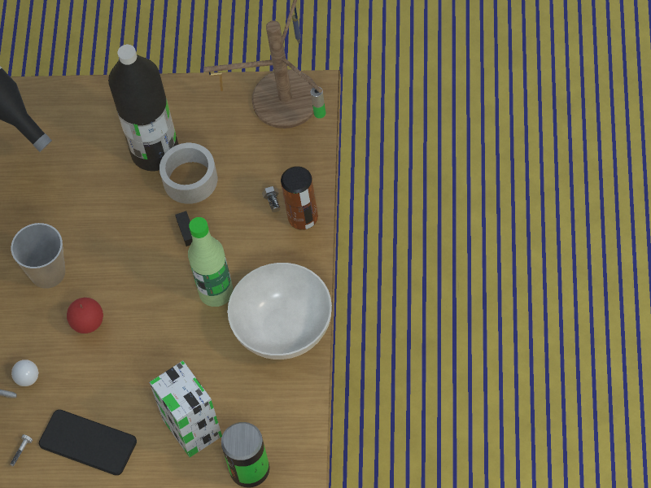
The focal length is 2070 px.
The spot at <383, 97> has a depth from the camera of 4.44 meters.
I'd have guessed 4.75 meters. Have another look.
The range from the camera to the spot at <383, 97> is 4.44 meters.
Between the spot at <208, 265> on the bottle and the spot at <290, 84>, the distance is 0.44 meters.
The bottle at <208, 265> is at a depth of 3.42 meters.
